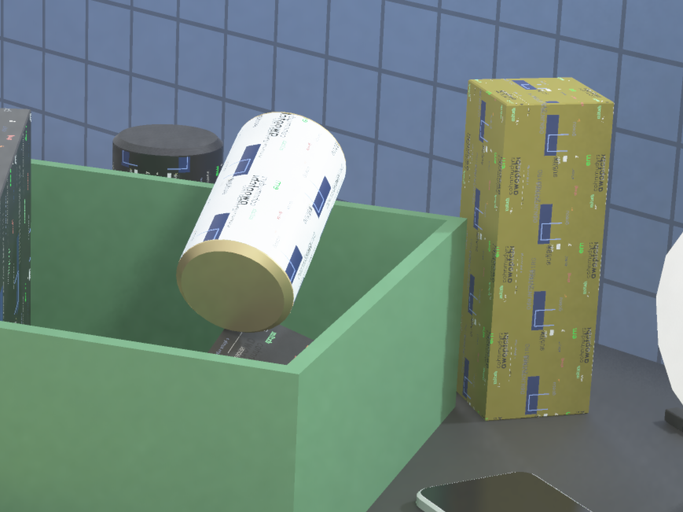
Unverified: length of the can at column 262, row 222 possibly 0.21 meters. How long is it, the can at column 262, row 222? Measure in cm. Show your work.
Distance ≈ 131.5 cm
Edges: (218, 326), (305, 117)
Apparent span = sqrt((305 - 218)^2 + (326 - 117)^2) = 226 px
Focal length ≈ 2360 px
Actual span = distance * apparent span / focal length = 131.5 * 226 / 2360 = 12.6 cm
